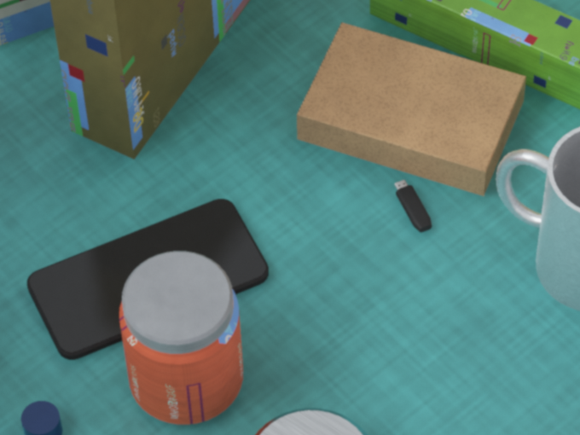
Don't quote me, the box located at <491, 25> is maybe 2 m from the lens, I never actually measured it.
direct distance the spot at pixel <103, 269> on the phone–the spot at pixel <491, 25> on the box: 0.3 m
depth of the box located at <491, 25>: 1.6 m
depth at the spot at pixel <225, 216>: 1.6 m
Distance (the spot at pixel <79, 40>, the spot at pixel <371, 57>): 0.2 m
